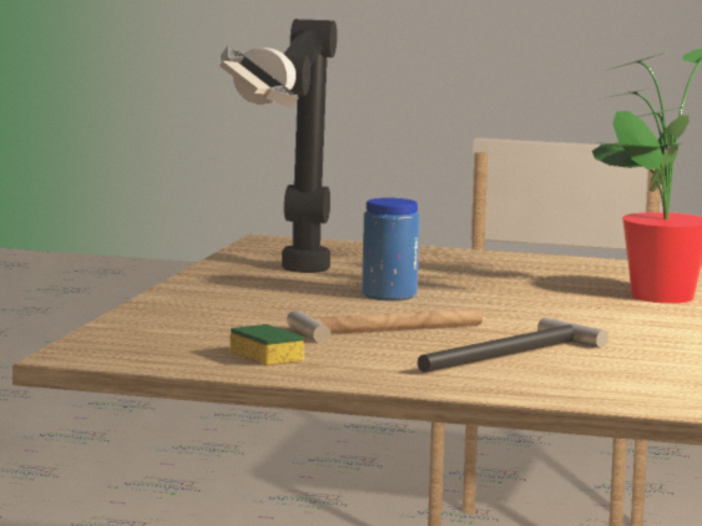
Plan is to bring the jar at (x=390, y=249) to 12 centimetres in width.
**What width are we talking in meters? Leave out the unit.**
0.09

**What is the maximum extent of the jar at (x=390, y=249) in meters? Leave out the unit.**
0.16

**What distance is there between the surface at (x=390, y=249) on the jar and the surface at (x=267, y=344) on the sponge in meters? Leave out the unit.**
0.5

